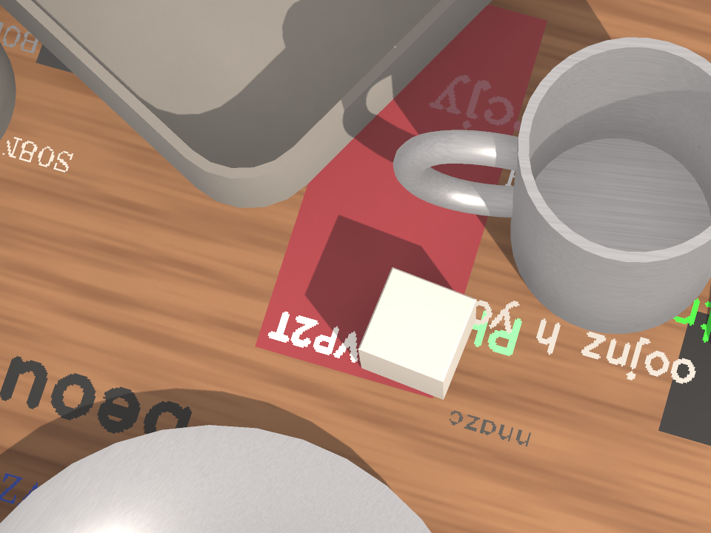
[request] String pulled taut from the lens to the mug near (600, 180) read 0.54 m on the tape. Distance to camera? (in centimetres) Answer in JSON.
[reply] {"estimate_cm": 54}
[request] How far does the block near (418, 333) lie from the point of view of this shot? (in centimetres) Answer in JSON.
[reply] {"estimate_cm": 51.4}
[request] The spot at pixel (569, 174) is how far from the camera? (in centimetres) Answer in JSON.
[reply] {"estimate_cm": 54.1}
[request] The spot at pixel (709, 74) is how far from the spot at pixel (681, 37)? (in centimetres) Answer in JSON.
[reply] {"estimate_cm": 7.4}
